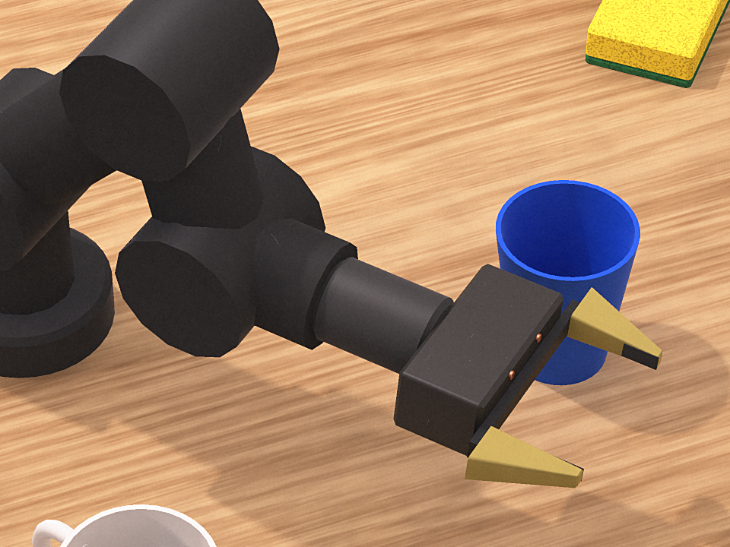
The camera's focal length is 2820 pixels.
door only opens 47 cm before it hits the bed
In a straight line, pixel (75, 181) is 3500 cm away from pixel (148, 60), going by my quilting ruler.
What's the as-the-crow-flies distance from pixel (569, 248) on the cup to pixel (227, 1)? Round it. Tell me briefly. Somewhere around 31 cm.
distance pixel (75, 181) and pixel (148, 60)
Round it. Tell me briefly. 3500 cm can't be right. It looks like about 14 cm.
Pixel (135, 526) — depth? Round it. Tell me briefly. Maybe 151 cm.
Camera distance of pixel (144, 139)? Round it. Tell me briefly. Looks like 149 cm.
